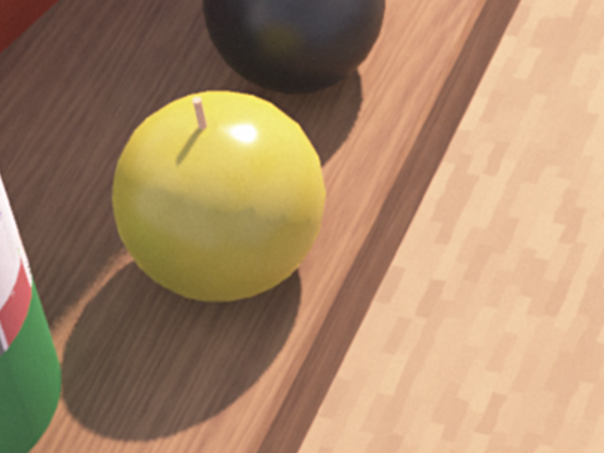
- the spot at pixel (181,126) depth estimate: 66 centimetres
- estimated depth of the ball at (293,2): 70.4 centimetres
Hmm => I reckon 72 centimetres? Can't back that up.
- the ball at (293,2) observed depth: 70.4 centimetres
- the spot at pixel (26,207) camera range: 72.7 centimetres
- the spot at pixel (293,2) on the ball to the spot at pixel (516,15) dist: 109.2 centimetres
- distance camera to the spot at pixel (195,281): 66 centimetres
